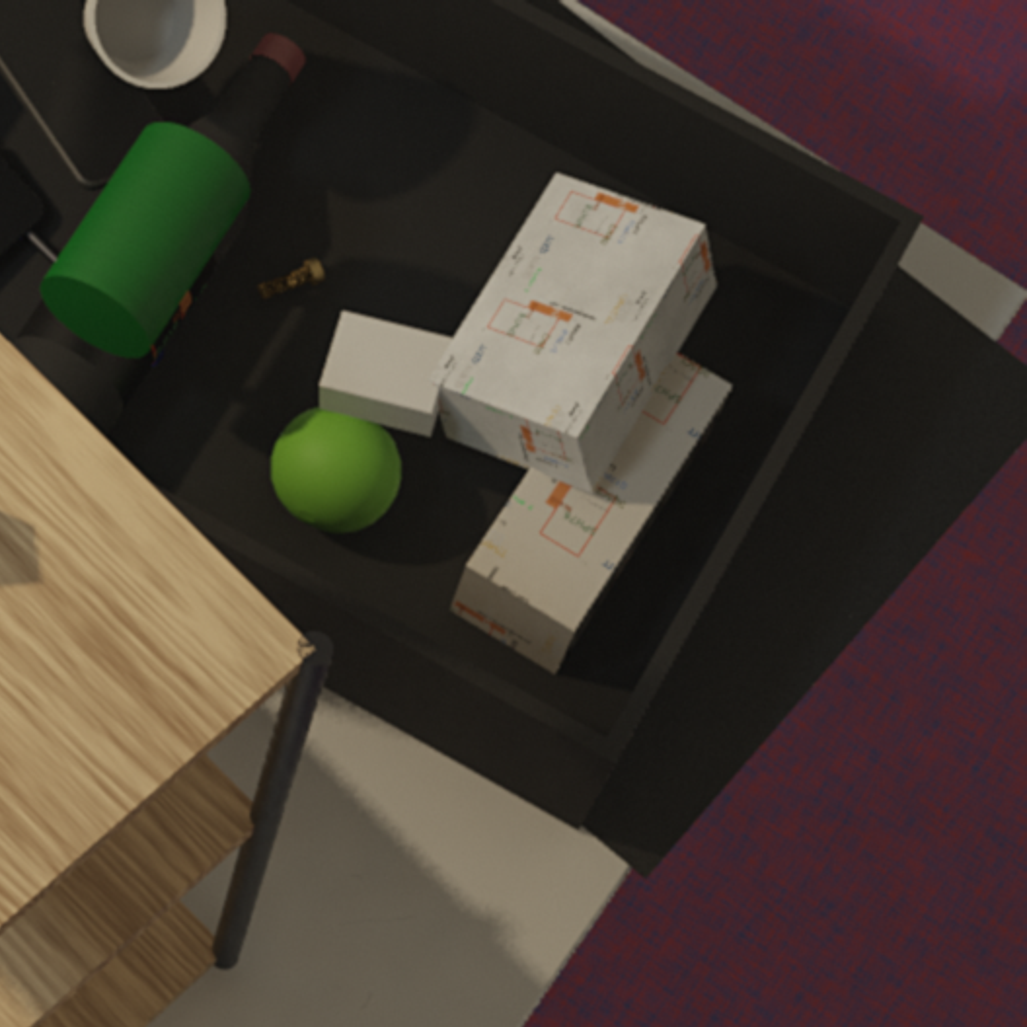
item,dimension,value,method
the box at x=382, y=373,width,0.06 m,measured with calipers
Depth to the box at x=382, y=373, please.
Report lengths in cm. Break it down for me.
True span ≈ 6.0 cm, as given
Edges: (328, 359), (436, 386)
Span in the image = sqrt((436 - 328)^2 + (386 - 359)^2) = 111 px
Focal length ≈ 3810 px
Distance from the camera = focal length * true span / span in the image = 3810 * 6.0 / 111 = 205.9 cm
